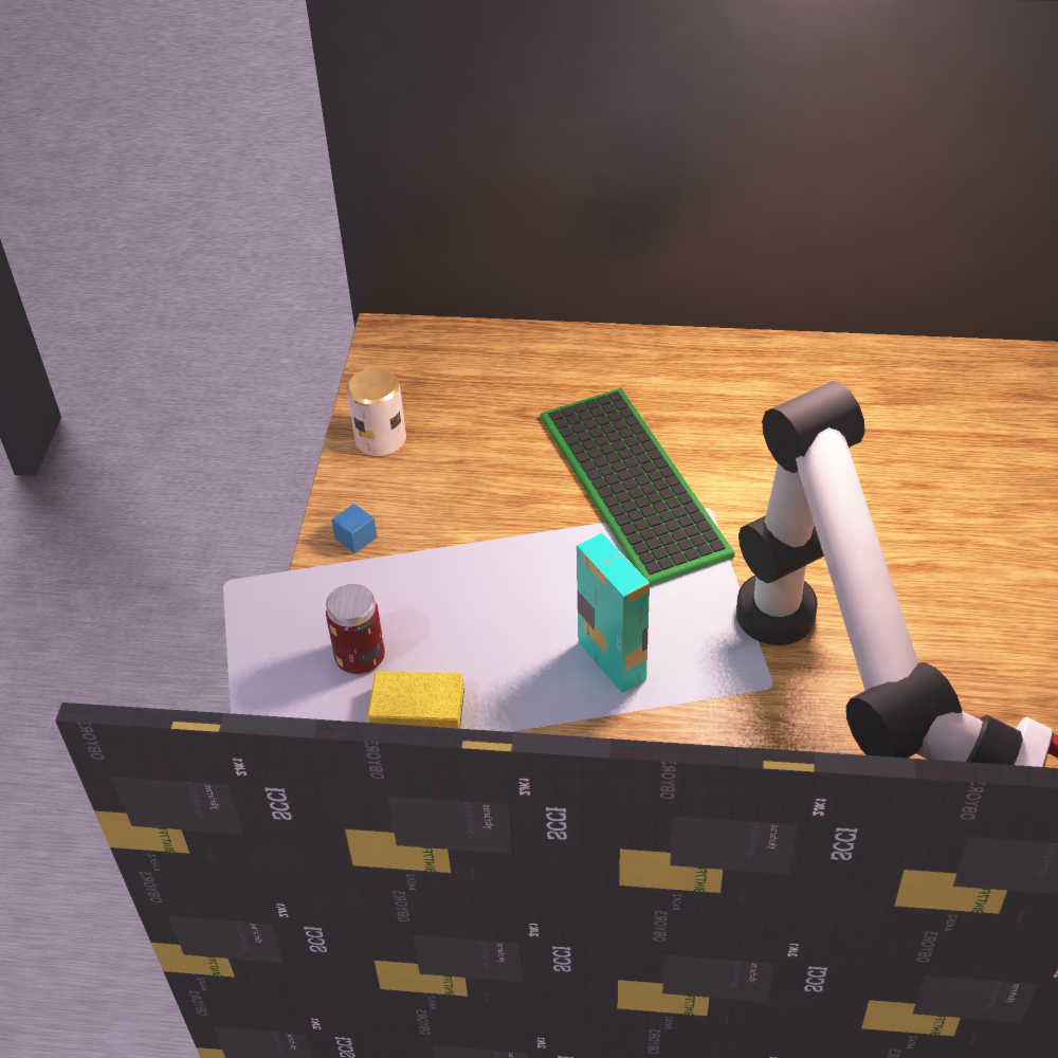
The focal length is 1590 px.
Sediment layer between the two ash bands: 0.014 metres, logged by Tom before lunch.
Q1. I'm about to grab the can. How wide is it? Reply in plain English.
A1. Around 0.07 metres across.

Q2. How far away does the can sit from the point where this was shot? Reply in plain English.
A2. Approximately 2.22 metres.

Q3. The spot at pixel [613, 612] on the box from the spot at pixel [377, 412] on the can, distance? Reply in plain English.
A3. It comes to 0.52 metres.

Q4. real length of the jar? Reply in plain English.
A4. I make the jar about 0.12 metres.

